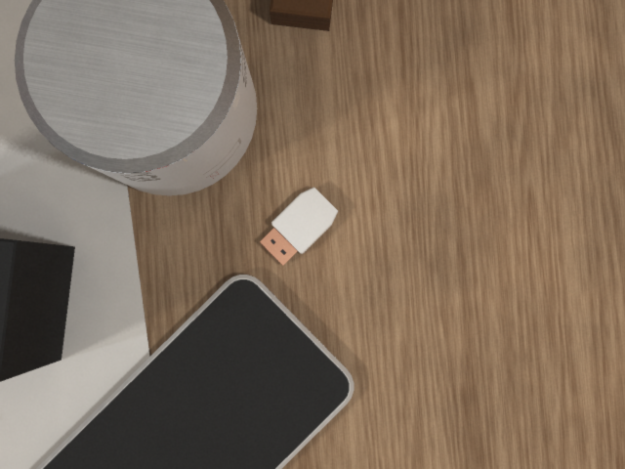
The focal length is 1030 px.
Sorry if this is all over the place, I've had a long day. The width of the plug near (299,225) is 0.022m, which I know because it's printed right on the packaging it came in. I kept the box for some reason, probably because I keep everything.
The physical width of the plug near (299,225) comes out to 0.022m.
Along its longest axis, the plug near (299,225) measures 0.039m.
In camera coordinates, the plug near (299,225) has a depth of 0.515m.
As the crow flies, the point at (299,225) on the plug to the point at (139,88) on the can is 0.143m.
